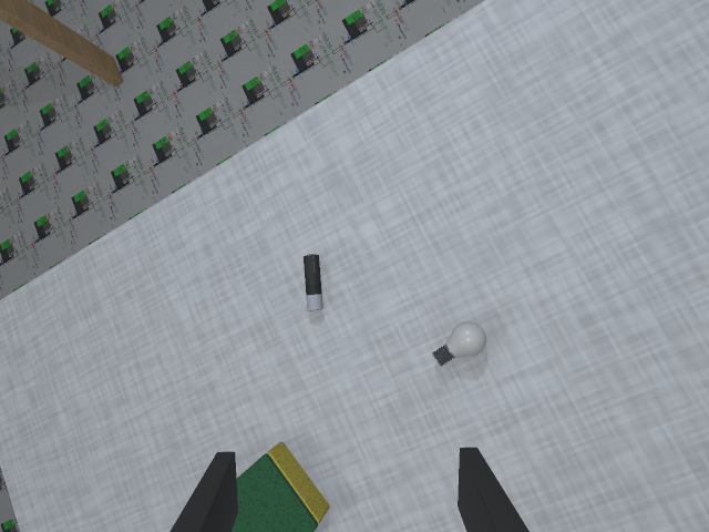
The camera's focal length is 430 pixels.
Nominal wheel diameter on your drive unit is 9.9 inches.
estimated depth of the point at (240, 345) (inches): 16
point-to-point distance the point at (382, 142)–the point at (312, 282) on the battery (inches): 6
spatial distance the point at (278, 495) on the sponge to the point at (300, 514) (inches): 1
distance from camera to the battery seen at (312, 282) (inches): 15
